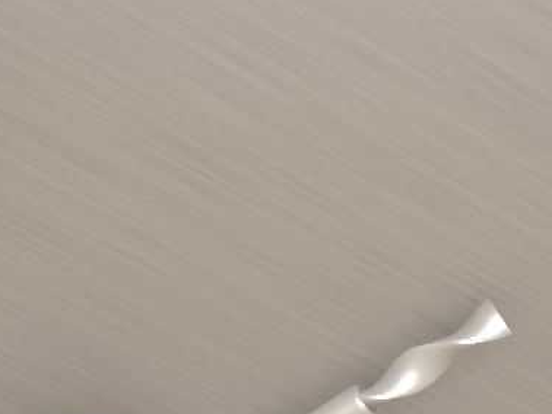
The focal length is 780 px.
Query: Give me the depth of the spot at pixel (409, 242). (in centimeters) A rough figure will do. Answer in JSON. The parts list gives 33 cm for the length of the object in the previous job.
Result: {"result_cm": 22}
